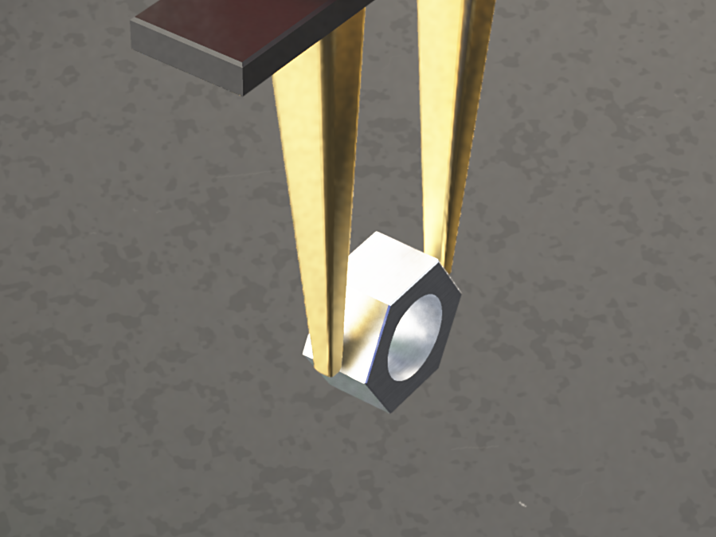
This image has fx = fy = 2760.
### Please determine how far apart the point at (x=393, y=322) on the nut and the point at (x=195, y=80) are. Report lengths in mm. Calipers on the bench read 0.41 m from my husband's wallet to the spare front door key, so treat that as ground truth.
496

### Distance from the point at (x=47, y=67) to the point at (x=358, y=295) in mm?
507

